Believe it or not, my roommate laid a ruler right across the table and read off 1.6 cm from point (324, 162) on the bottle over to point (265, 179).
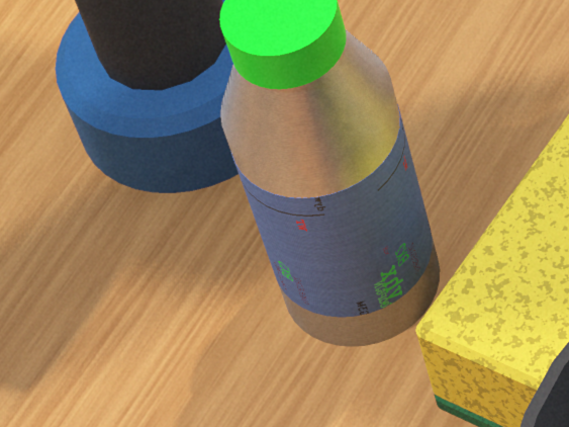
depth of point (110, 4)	56.6 cm.
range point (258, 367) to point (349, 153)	7.9 cm.
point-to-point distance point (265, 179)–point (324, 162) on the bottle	1.6 cm.
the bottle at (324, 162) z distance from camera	51.2 cm.
